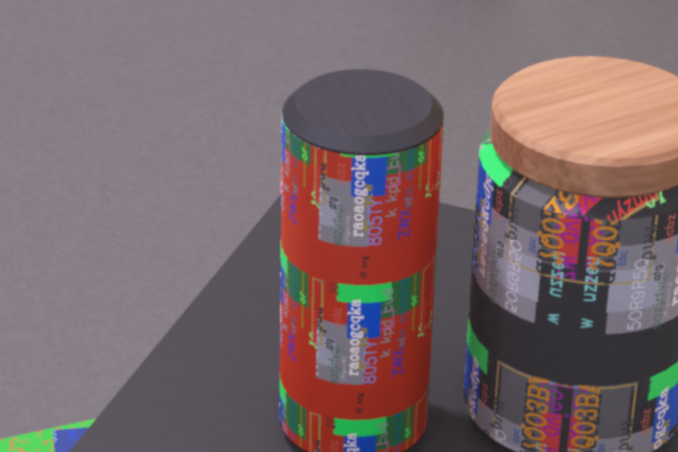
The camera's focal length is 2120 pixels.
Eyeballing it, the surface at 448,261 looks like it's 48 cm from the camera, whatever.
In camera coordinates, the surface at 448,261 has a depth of 86 cm.
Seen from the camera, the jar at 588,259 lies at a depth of 69.5 cm.
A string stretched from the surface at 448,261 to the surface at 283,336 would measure 14.3 cm.
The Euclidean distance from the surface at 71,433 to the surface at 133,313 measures 125.6 cm.
